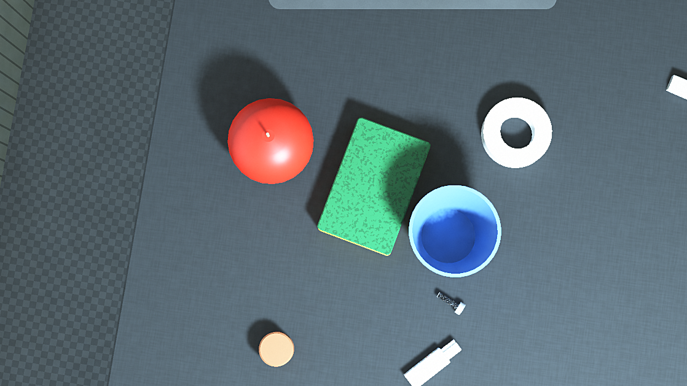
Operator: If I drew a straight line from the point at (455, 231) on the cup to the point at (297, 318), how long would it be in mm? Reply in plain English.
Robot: 166 mm
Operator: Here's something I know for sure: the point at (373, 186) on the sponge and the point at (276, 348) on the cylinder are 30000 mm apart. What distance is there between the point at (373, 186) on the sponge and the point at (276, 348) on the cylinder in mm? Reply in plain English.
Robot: It looks closer to 171 mm, so I'd double-check that 30000 mm.
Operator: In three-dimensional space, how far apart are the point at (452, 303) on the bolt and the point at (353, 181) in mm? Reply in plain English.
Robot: That's roughly 144 mm.
